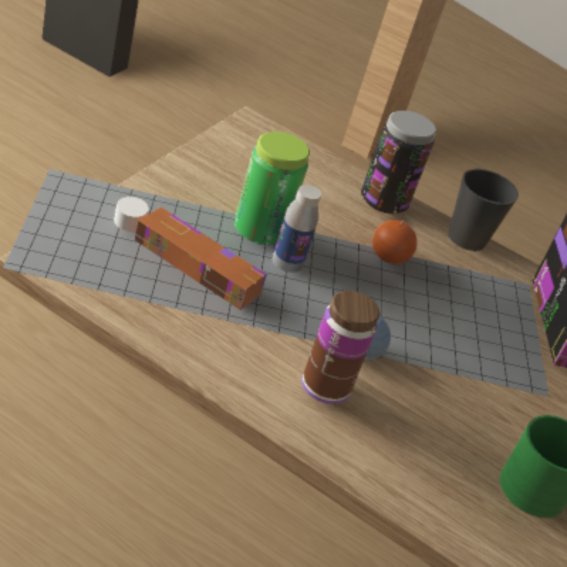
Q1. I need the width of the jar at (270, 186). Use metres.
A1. 0.07

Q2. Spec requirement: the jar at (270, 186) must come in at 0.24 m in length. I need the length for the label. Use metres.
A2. 0.15

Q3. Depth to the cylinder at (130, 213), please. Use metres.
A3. 1.35

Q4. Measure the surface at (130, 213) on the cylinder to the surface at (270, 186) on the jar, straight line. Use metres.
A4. 0.19

